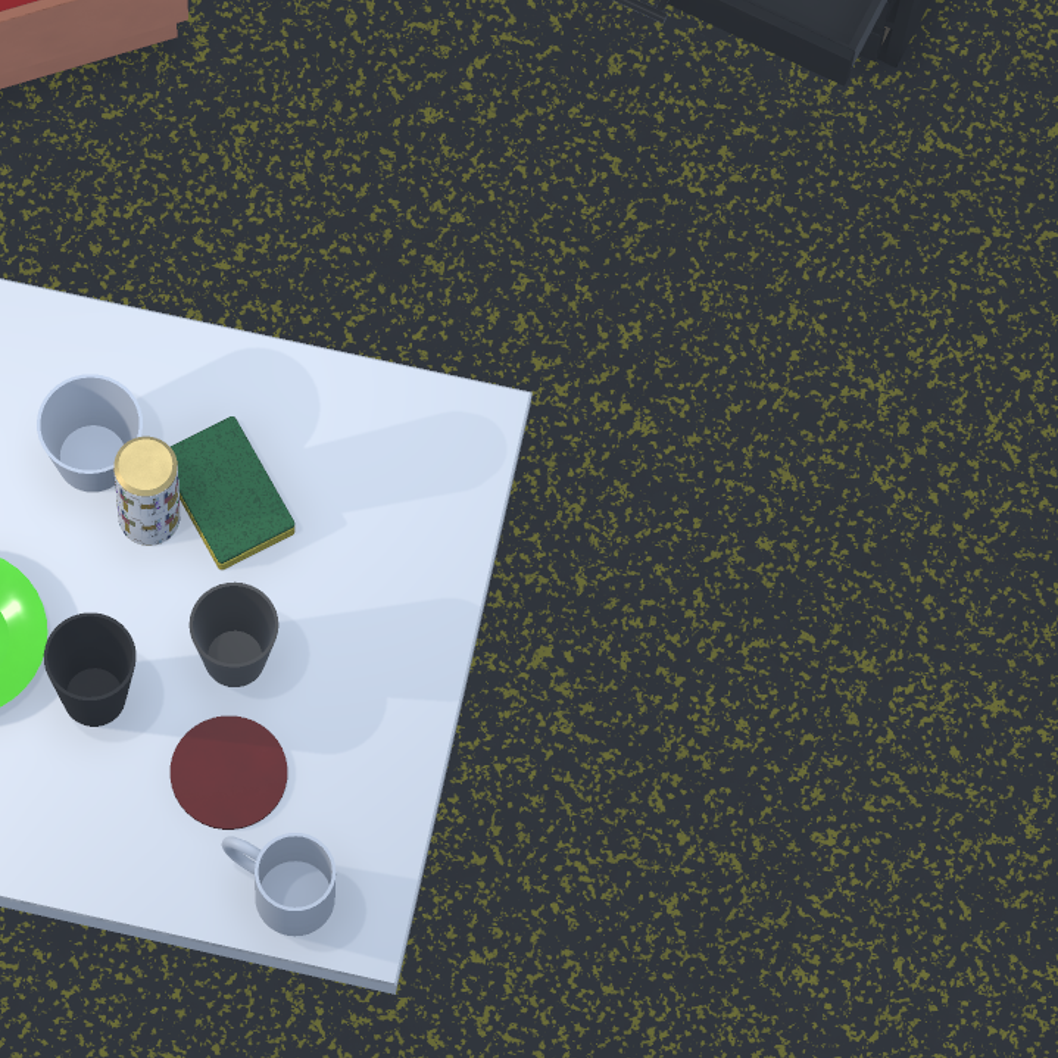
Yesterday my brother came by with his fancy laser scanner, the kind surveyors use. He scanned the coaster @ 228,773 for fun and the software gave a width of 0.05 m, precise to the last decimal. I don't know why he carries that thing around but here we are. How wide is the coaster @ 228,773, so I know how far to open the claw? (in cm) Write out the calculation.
Physical size ≈ 5.0 cm (your figure)
So the width is 5.0 cm.
